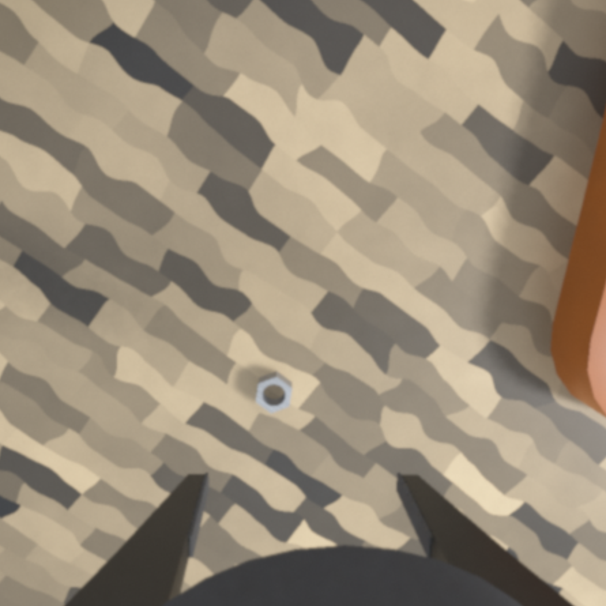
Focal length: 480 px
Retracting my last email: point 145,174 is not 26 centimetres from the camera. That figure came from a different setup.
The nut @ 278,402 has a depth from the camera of 22.9 centimetres.
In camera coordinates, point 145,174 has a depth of 21 centimetres.
